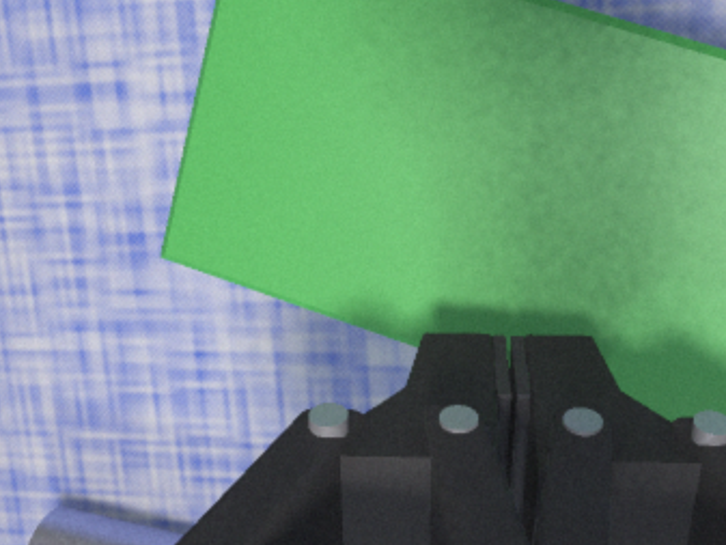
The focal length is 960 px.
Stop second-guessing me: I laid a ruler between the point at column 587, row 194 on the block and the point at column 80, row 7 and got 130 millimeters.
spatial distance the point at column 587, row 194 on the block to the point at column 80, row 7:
130 millimeters
